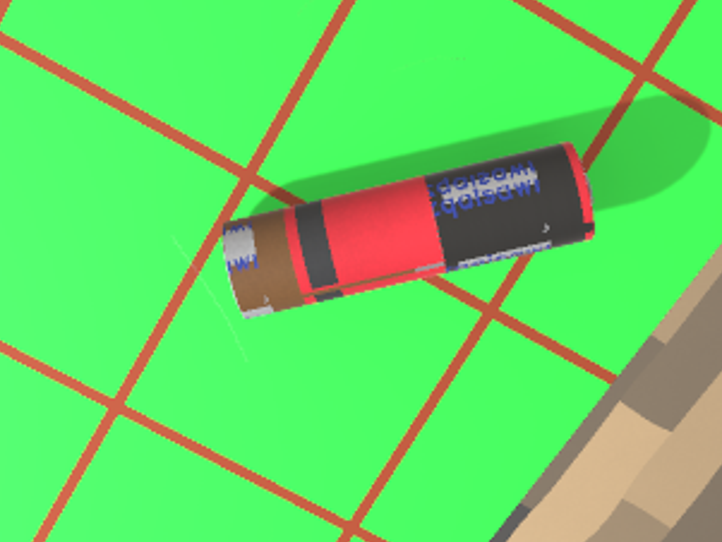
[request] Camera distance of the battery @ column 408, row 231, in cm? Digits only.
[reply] 20.7
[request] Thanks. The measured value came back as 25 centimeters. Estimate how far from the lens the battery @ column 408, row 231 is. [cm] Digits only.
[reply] 25
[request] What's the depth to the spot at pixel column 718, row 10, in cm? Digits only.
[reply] 25.9
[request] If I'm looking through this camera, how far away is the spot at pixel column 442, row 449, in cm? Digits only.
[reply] 28.9
